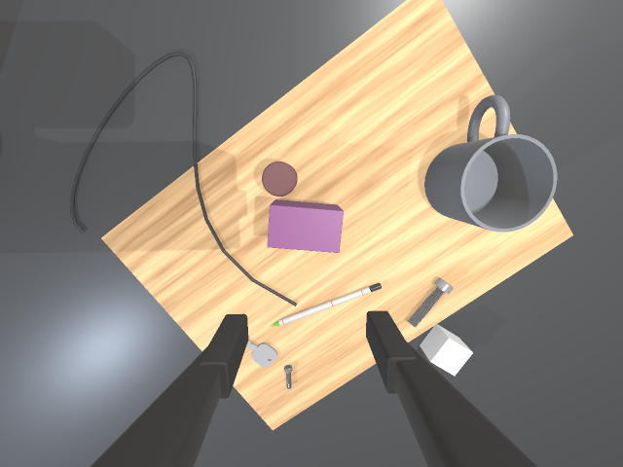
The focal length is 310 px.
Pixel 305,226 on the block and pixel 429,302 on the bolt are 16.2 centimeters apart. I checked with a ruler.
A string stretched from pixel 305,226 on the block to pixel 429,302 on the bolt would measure 16.2 centimeters.
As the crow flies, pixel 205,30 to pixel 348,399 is 41 centimeters.
